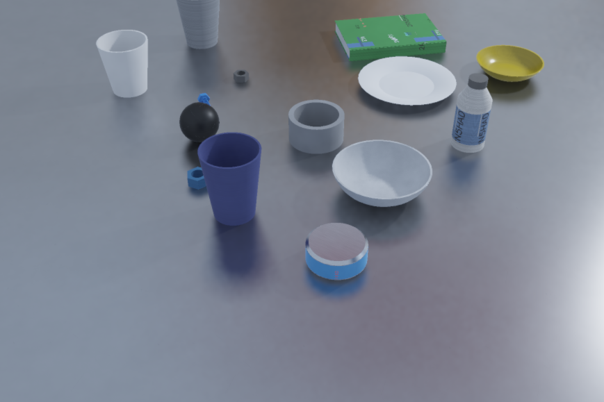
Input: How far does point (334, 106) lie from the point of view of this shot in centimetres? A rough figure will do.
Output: about 121 cm
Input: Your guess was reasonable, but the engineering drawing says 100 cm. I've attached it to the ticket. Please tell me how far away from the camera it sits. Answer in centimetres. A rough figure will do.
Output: 100 cm
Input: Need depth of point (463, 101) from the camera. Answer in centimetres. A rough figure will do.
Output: about 94 cm
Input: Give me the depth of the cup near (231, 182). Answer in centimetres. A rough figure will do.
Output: about 81 cm
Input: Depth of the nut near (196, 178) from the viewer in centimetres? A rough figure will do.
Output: about 91 cm
